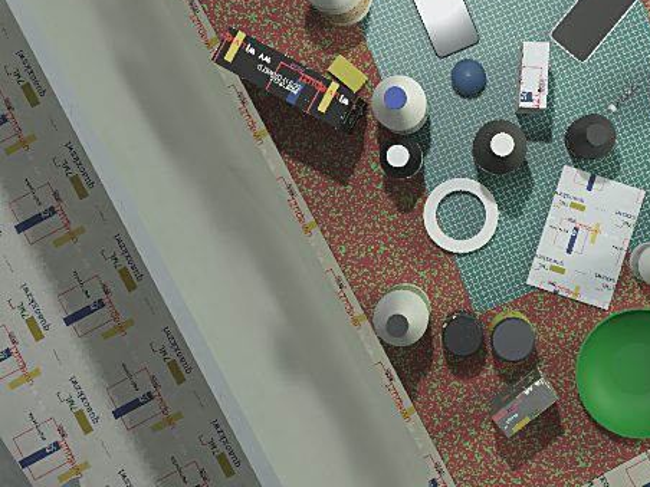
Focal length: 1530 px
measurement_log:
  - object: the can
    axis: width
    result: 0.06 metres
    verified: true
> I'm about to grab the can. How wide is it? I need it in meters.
0.06
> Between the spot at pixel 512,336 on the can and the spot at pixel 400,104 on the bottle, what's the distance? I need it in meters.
0.39
